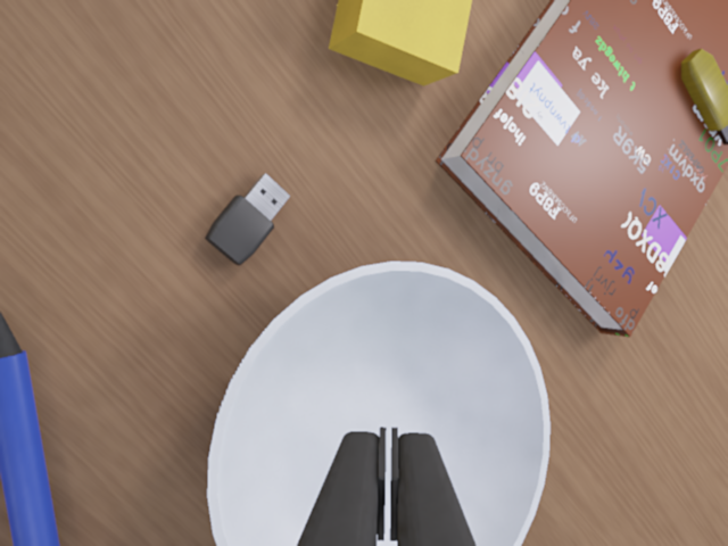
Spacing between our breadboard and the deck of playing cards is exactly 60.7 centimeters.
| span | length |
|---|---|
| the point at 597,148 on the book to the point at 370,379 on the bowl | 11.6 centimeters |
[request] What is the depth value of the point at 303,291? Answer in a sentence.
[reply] The z-distance from the camera to the point at 303,291 is 22 centimeters.
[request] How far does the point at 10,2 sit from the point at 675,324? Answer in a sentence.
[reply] From the point at 675,324 to the point at 10,2 it is 26.4 centimeters.
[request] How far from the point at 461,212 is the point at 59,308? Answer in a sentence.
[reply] Between the point at 59,308 and the point at 461,212, the distance is 13.2 centimeters.
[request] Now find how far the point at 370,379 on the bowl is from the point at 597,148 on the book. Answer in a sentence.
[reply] Taking depth into account, the point at 597,148 on the book and the point at 370,379 on the bowl are 11.6 centimeters apart.
